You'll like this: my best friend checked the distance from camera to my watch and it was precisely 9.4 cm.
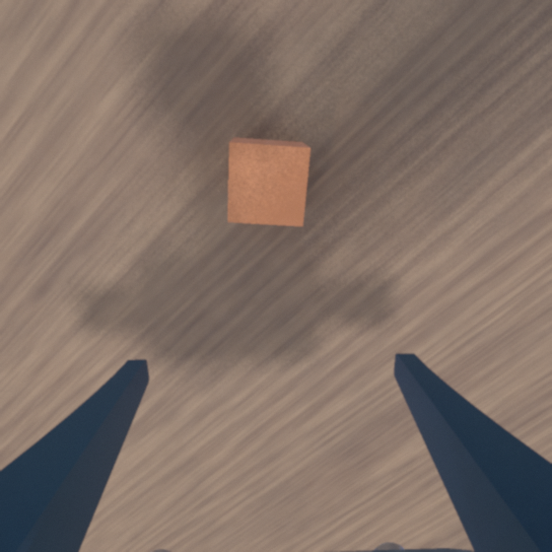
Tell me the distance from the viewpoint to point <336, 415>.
Roughly 24.6 cm.
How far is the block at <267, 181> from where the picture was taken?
Roughly 15.7 cm.
